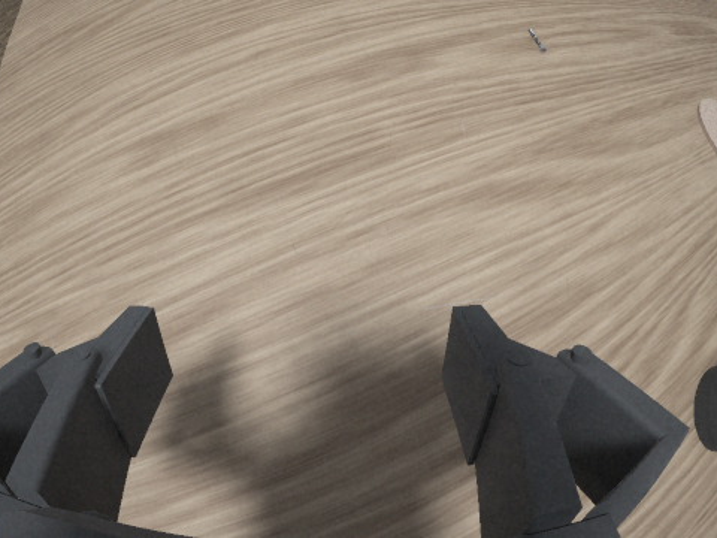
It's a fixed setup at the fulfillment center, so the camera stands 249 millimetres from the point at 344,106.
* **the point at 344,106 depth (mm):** 249
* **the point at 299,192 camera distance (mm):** 224
